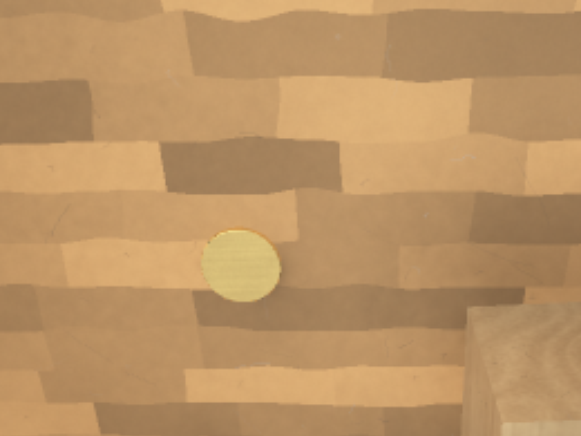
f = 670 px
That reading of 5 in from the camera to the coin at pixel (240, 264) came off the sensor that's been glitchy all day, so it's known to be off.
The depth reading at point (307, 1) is 5.8 in.
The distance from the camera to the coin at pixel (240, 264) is 6.6 in.
